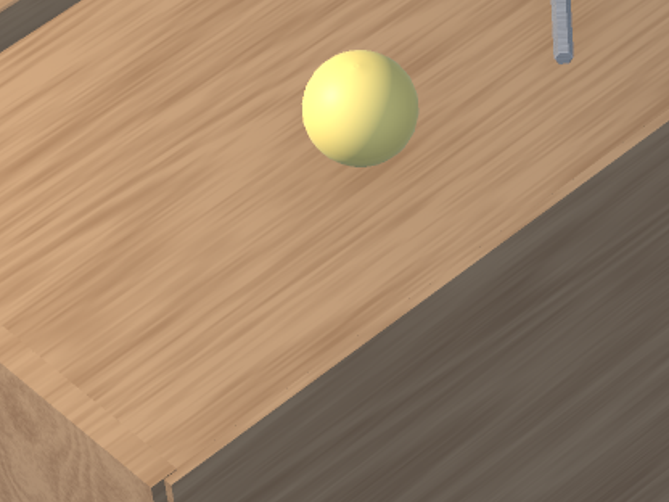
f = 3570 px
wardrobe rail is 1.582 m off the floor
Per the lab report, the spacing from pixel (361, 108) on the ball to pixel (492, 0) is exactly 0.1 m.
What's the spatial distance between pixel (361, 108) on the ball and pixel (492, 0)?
0.1 m
